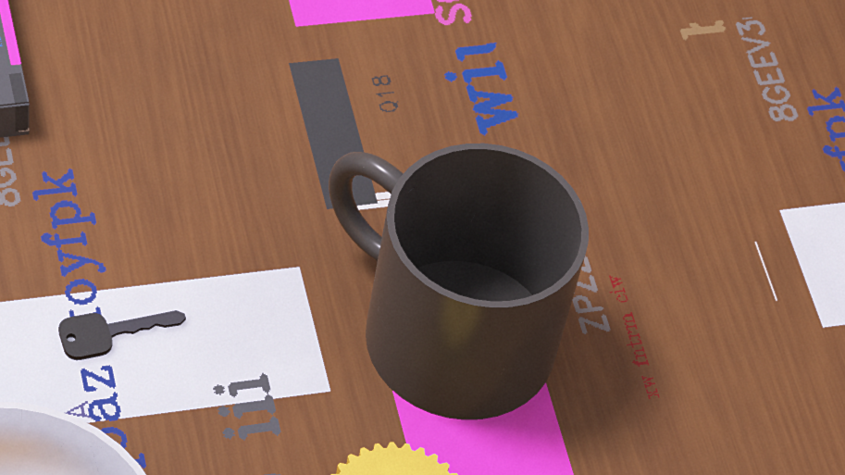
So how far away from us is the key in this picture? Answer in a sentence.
The key sits 1156 millimeters from the camera.
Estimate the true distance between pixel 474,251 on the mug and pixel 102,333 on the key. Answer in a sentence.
Going straight from pixel 474,251 on the mug to pixel 102,333 on the key covers 165 millimeters.
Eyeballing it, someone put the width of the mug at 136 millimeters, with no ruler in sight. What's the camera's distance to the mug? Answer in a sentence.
The depth of the mug is 1195 millimeters.
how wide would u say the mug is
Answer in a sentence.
The width across the mug works out to 89 millimeters.
